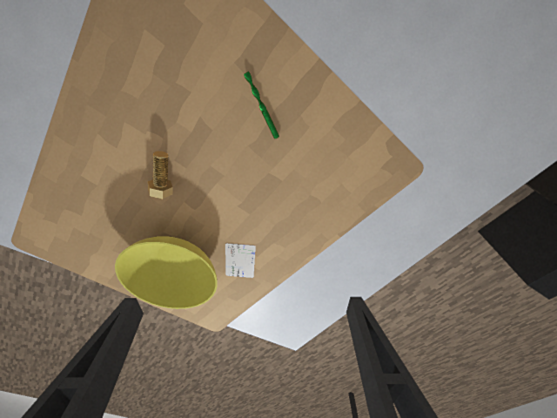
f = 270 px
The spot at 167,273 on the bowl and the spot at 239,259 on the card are 14.6 centimetres apart.
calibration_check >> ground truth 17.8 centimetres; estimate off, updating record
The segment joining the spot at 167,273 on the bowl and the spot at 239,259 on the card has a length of 17.8 centimetres.
